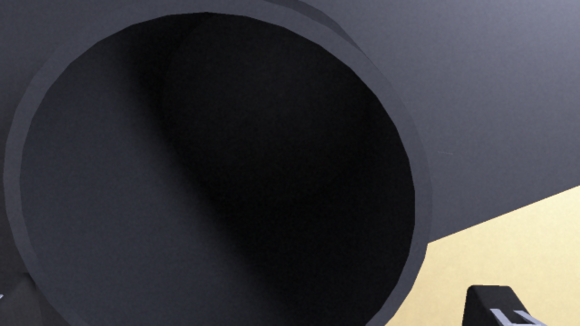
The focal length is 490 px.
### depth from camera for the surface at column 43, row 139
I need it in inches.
It's 3.7 inches away.

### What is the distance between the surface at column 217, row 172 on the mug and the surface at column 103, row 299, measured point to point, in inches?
The distance is about 3.2 inches.

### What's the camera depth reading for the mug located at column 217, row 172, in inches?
7.2 inches.

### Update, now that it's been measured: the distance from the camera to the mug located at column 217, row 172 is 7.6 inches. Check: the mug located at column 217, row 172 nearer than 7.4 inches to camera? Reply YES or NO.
NO.

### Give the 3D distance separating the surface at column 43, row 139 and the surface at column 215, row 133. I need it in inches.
I get 3.6 inches.

